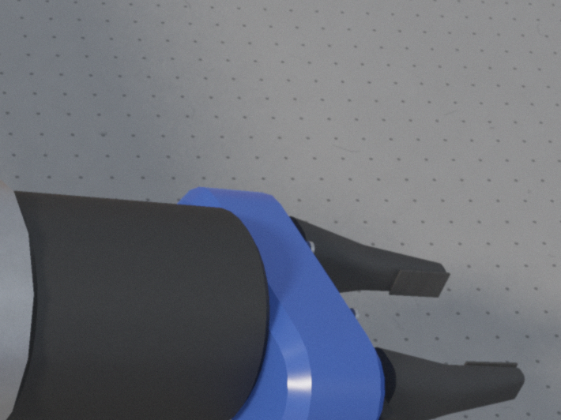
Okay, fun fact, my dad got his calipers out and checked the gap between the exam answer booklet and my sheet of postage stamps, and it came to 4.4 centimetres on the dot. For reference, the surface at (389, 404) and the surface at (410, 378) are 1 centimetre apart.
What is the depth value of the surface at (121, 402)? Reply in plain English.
The camera is 44.2 centimetres from the surface at (121, 402).
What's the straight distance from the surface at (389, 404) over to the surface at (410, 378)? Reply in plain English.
Straight line: 1 centimetre.
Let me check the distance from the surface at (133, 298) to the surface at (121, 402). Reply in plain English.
I get 3.1 centimetres.
